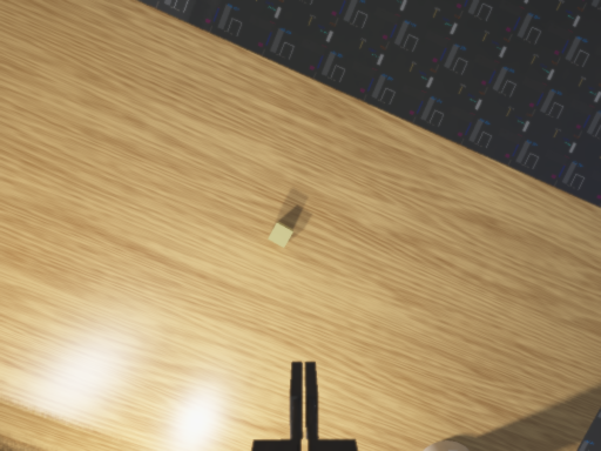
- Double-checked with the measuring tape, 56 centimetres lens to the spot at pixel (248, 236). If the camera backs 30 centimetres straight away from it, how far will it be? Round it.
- 86 centimetres
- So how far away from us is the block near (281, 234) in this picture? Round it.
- 53 centimetres
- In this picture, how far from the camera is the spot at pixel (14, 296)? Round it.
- 56 centimetres
